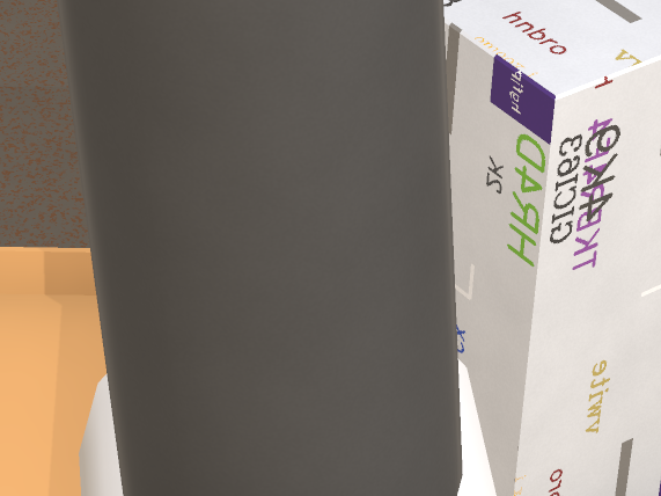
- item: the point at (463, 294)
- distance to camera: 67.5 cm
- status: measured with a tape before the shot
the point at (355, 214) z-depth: 44.7 cm
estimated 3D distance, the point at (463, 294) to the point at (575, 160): 5.4 cm
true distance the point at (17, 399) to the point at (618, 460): 15.7 cm
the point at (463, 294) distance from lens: 67.5 cm
